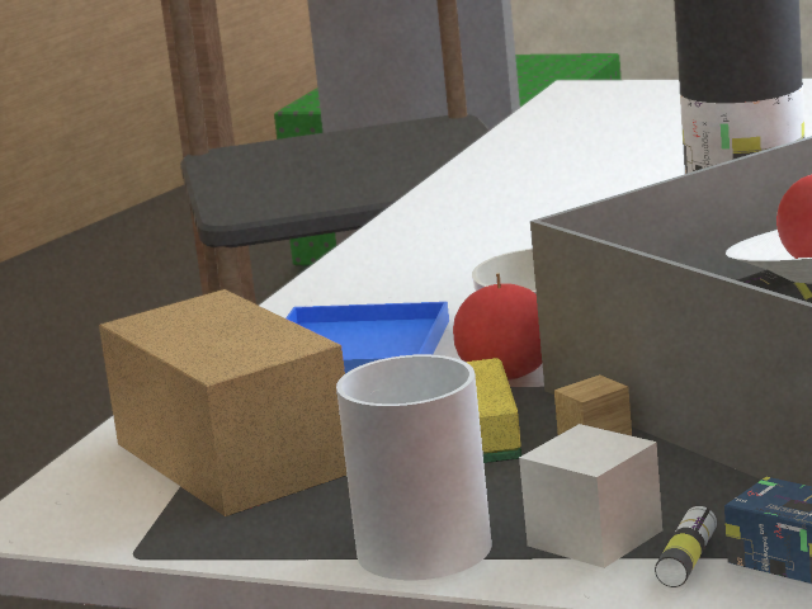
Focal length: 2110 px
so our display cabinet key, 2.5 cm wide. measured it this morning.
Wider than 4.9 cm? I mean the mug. yes
